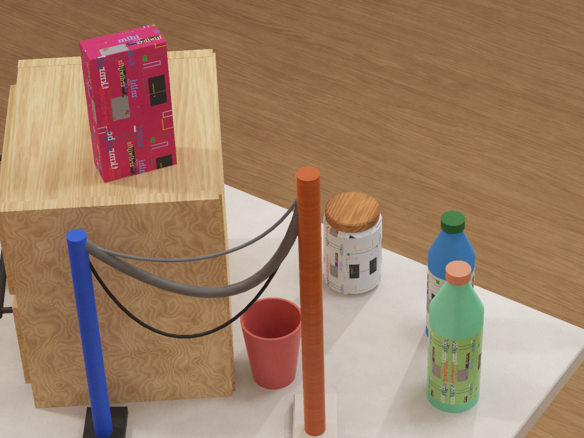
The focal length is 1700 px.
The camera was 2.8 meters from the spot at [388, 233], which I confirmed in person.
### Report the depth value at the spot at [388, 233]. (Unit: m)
2.8

